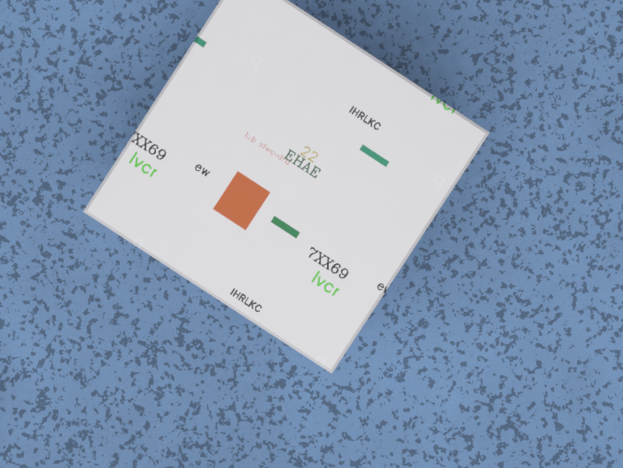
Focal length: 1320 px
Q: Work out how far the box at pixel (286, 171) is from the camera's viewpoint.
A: roughly 321mm
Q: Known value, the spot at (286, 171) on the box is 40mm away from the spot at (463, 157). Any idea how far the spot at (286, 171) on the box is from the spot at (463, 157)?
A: 40mm
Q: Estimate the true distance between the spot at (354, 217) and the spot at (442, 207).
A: roughly 117mm
